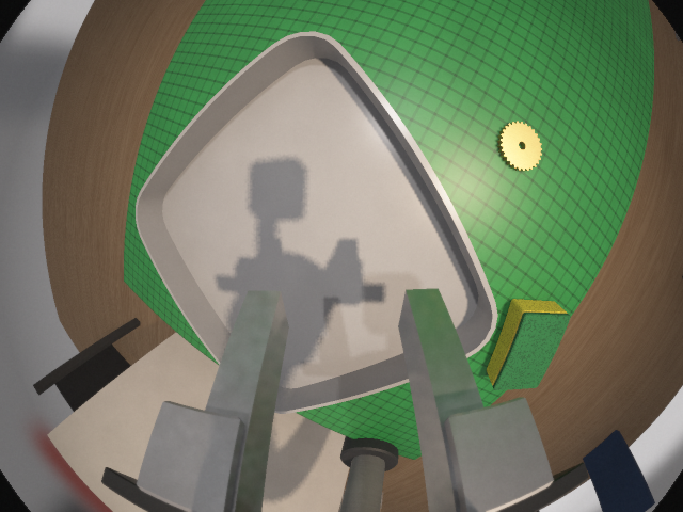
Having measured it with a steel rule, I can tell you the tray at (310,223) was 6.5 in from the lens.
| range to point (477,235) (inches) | 5.7 |
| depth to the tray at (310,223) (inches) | 6.5 |
